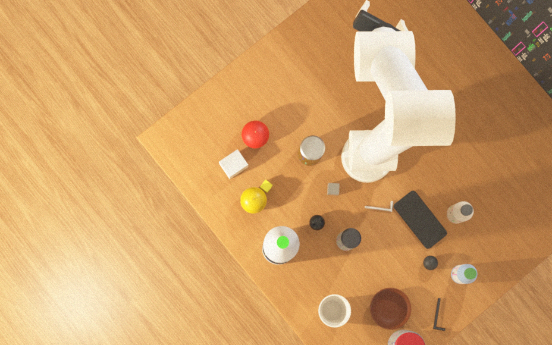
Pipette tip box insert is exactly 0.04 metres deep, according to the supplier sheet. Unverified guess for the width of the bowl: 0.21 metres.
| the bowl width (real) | 0.11 metres |
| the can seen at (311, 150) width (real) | 0.06 metres |
